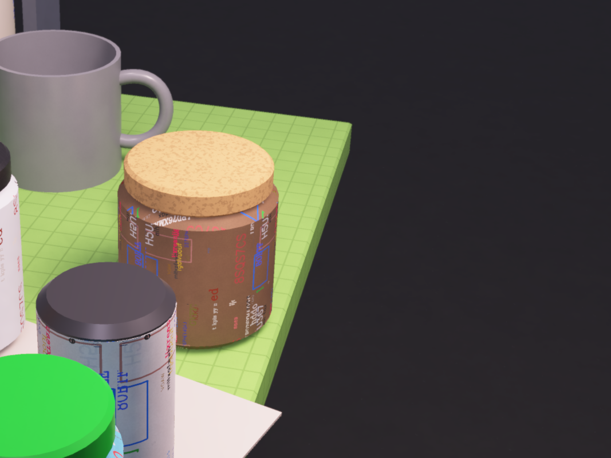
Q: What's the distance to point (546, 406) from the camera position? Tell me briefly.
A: 208.2 centimetres from the camera.
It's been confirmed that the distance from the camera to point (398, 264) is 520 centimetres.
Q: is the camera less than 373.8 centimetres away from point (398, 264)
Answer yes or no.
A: No.
